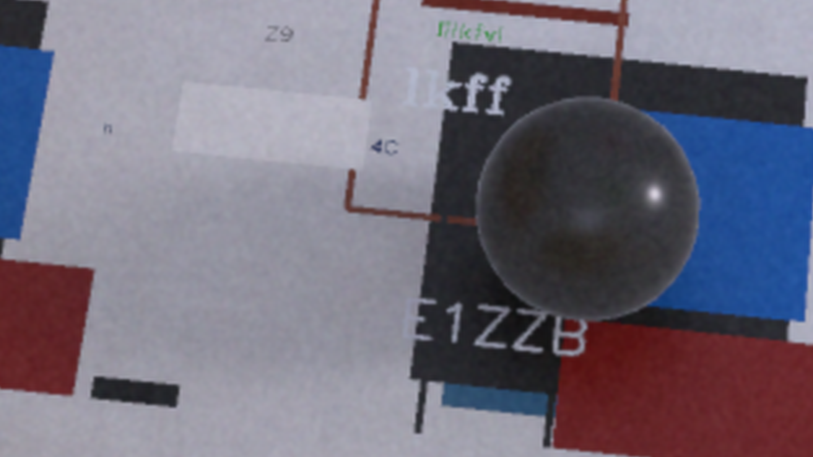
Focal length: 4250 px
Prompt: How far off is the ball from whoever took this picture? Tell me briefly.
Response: Depth: 1.24m.

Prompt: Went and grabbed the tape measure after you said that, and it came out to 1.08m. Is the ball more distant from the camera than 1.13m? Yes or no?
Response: no

